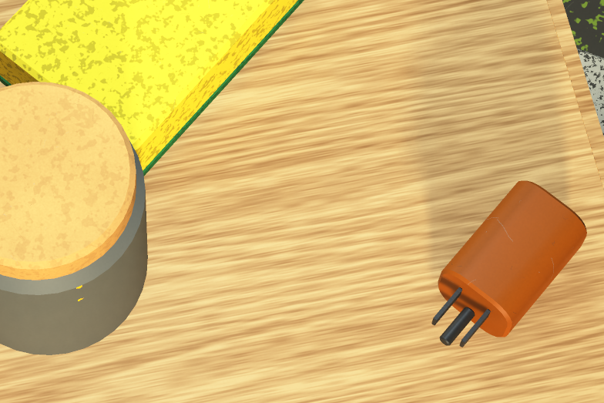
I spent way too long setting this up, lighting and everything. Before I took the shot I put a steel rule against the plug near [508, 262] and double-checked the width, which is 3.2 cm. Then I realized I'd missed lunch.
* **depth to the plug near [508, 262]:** 76.9 cm
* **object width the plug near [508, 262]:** 3.2 cm
